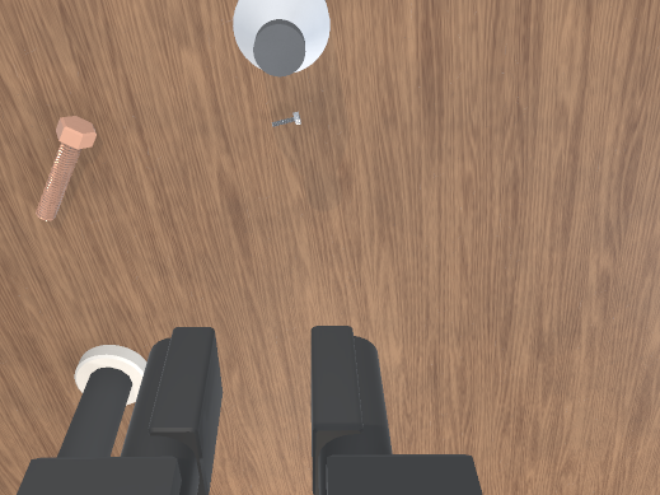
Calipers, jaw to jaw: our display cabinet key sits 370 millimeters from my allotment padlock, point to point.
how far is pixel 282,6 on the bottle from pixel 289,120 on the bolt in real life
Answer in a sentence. They're about 210 millimeters apart.
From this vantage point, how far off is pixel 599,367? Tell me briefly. Depth: 766 millimeters.
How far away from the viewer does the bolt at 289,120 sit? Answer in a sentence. It's about 547 millimeters away.
